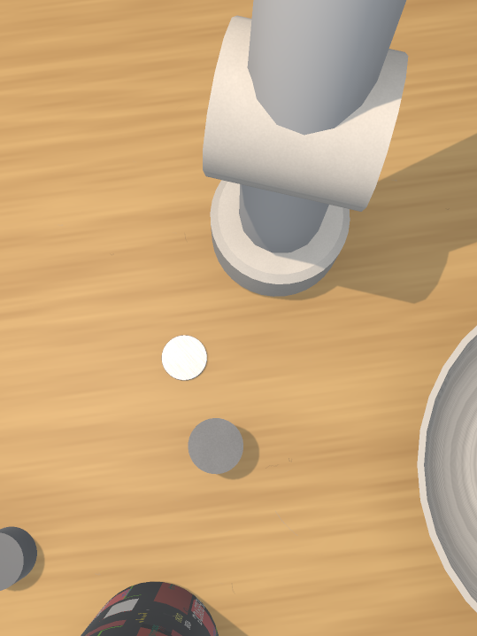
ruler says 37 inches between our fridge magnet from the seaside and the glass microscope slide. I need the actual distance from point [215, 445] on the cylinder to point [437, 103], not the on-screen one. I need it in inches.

The direct distance between point [215, 445] on the cylinder and point [437, 103] works out to 9.1 inches.

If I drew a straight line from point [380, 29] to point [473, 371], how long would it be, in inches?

The 3D distance between point [380, 29] and point [473, 371] comes to 7.7 inches.

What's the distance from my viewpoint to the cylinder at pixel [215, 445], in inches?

The cylinder at pixel [215, 445] is at a depth of 12.1 inches.

